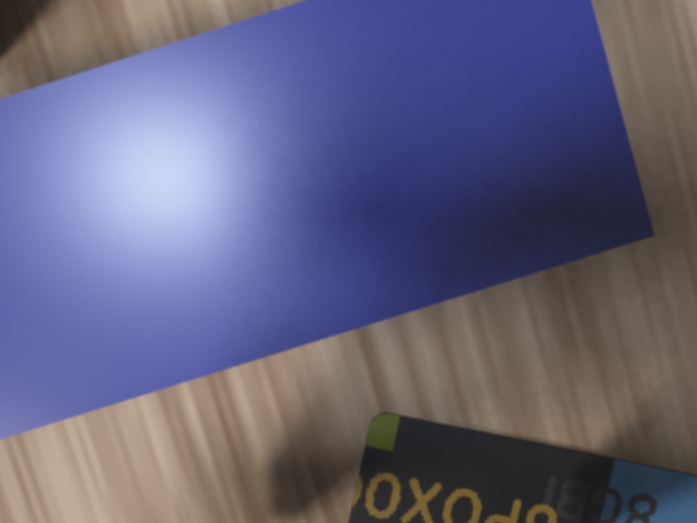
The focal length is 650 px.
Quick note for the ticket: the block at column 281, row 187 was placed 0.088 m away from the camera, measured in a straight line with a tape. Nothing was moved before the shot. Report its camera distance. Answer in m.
0.088
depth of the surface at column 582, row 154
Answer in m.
0.088
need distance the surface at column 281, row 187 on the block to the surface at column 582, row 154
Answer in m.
0.041
